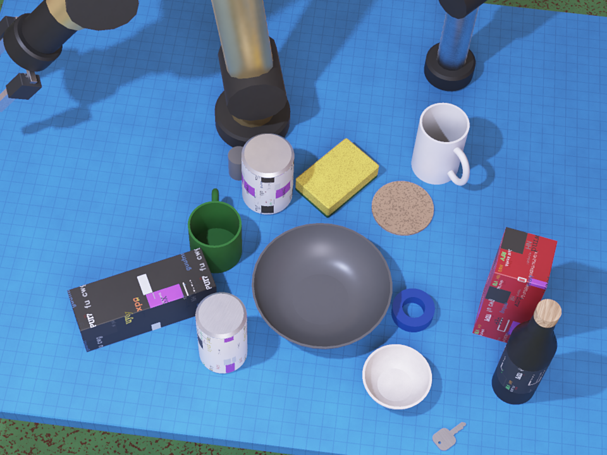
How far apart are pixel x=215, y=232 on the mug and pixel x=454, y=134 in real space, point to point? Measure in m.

I get 0.38 m.

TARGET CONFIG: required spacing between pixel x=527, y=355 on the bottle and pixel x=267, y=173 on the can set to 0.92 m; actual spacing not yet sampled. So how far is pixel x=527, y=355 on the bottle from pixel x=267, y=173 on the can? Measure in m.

approx 0.44 m

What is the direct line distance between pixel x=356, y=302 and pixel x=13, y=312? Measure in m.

They're about 0.48 m apart.

